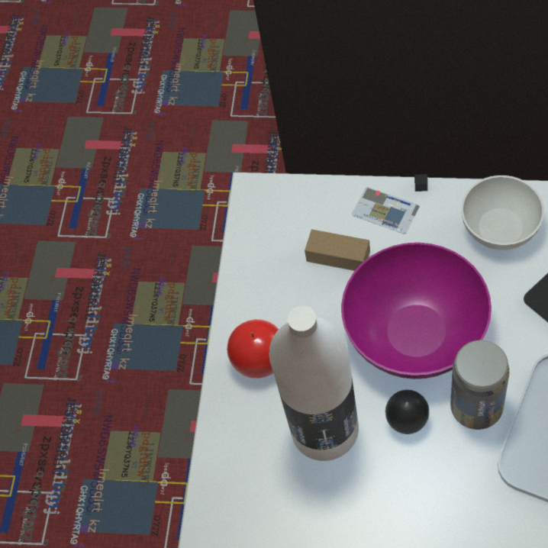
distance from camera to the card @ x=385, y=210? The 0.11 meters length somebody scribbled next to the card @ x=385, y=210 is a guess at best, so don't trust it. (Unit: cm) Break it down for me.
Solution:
Actual span ≈ 8.5 cm
Edges: (358, 200), (412, 219)
Span in pixels = √((412 − 358)² + (219 − 200)²) = 57 px
Focal length ≈ 1090 px
Distance = focal length × actual span / span in pixels = 1090 × 8.5 / 57 = 162.5 cm
